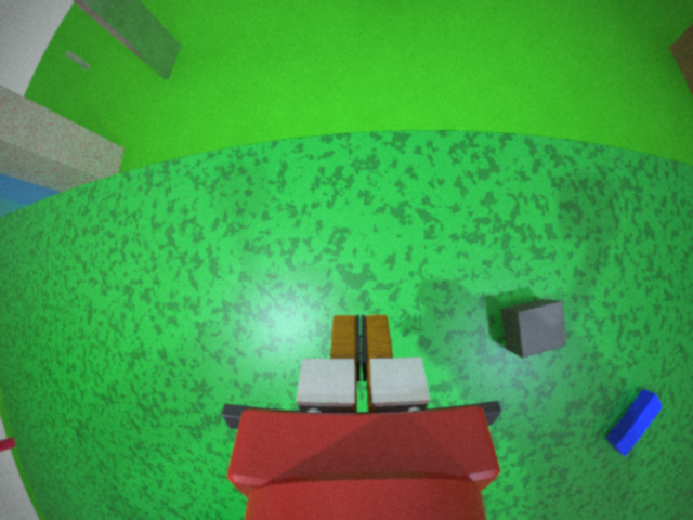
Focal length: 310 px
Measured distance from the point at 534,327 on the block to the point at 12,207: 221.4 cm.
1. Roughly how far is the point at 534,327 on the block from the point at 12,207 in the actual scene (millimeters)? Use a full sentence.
A straight line from the point at 534,327 on the block to the point at 12,207 would be 2214 mm long.
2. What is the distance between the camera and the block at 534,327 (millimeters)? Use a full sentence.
Along the camera's viewing axis, the block at 534,327 is 190 mm out.
